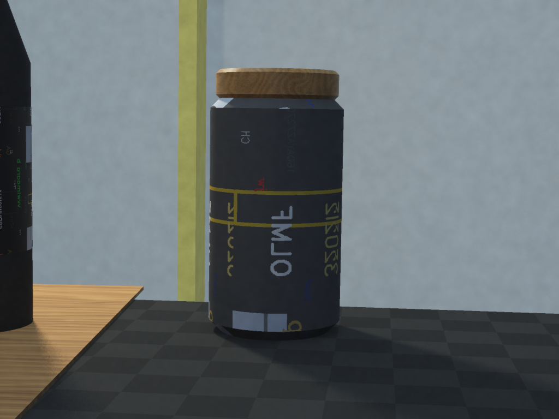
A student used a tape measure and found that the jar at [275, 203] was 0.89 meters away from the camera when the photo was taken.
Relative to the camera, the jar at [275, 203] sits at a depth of 0.89 meters.
